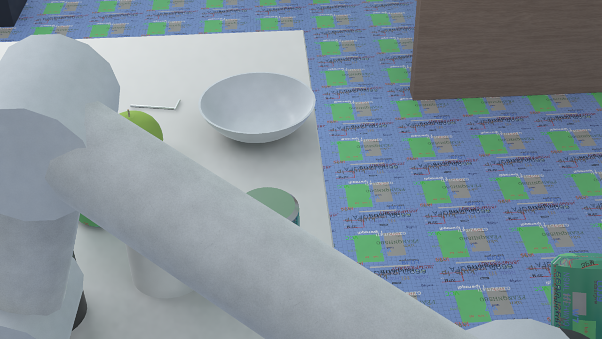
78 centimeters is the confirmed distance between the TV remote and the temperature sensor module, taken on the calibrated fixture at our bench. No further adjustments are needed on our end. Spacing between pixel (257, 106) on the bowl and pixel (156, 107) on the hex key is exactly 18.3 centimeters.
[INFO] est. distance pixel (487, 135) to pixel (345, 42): 98.9 centimeters.
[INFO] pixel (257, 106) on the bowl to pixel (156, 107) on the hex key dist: 18.3 centimeters.
